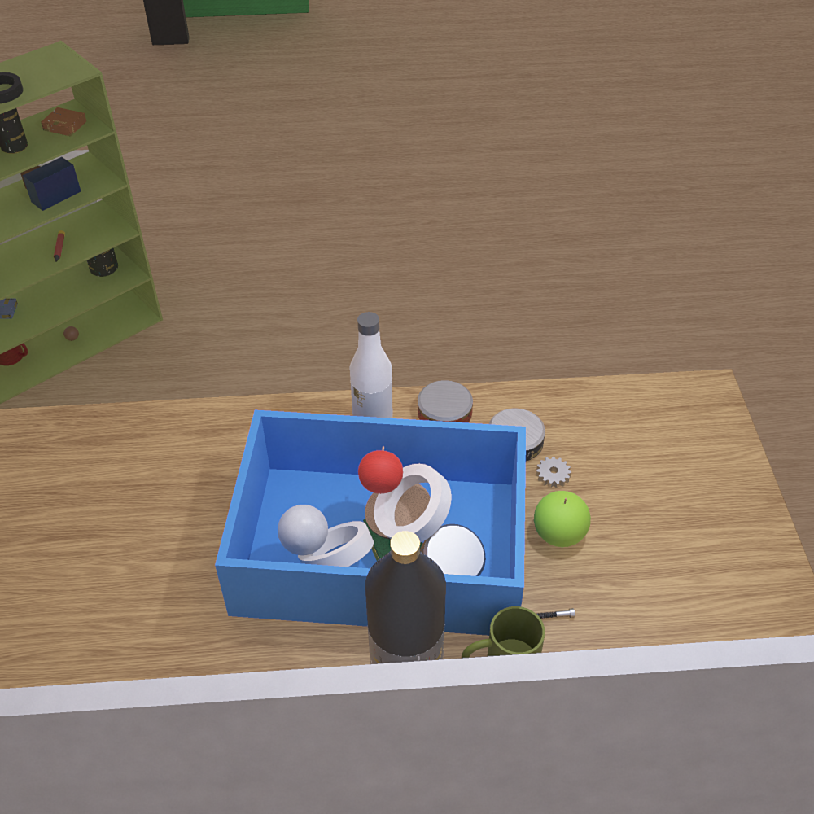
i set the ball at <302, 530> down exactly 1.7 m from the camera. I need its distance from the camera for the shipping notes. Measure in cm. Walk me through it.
Depth ≈ 170.0 cm (as stated)
So the depth is 170.0 cm.
